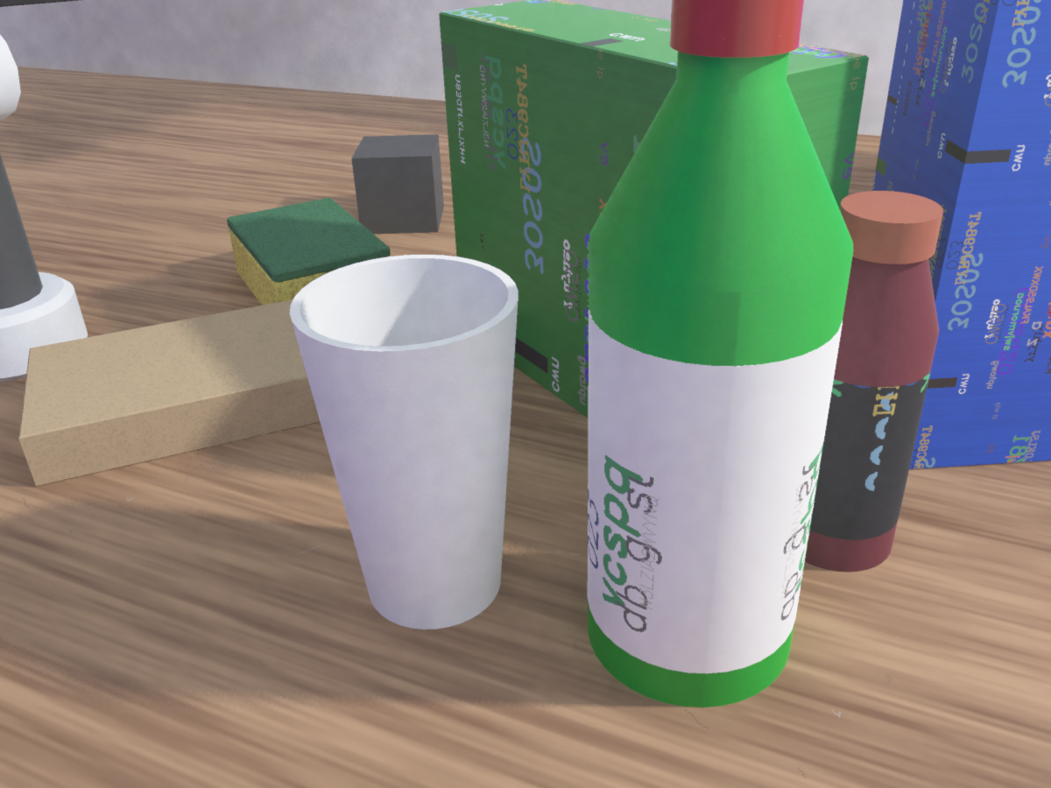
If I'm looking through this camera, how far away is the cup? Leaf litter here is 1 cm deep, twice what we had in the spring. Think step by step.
Physical size ≈ 5.7 cm
Endpoints: (333, 464), (510, 414)
Apparent size = √((510 - 333)² + (464 - 414)²) = 184 px
Focal length ≈ 930 px
Distance from the camera = focal length · physical size / apparent size = 930 · 5.7 / 184 = 28.8 cm
